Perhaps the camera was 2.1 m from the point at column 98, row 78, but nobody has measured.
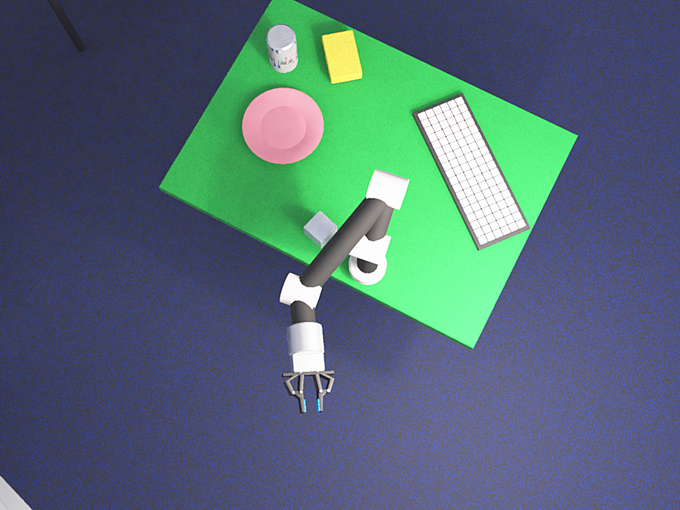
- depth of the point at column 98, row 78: 2.93 m.
